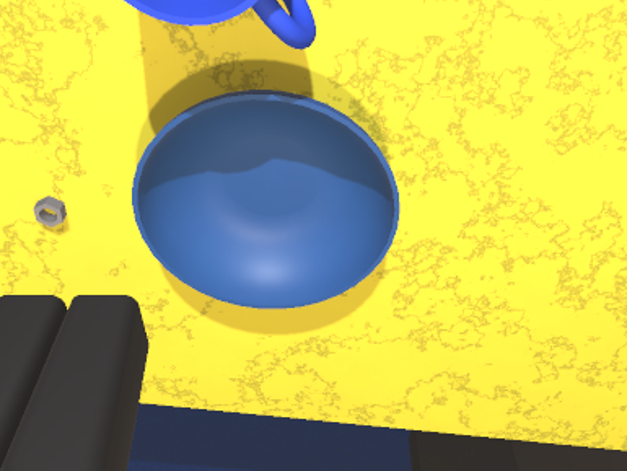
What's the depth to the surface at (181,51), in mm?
365 millimeters
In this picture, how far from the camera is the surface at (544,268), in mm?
459 millimeters
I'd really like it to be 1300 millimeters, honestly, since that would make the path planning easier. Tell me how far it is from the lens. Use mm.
459 millimeters
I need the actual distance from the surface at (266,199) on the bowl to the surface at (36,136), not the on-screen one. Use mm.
137 millimeters
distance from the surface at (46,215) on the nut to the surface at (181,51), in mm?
145 millimeters
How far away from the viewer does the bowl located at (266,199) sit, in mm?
420 millimeters
